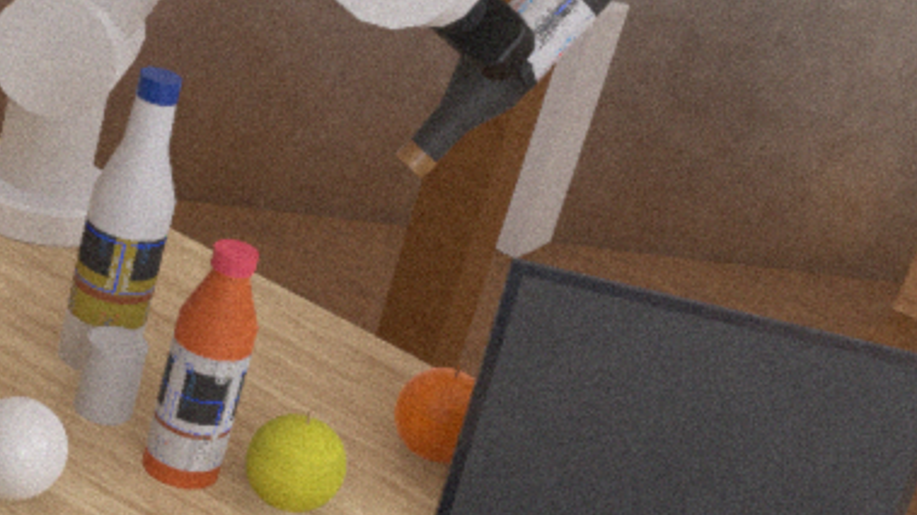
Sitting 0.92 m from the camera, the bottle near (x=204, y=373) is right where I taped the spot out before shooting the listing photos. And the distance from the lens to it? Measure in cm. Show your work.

Distance: about 92.0 cm, as given
No estimate is needed, so the answer is 92.0 cm.
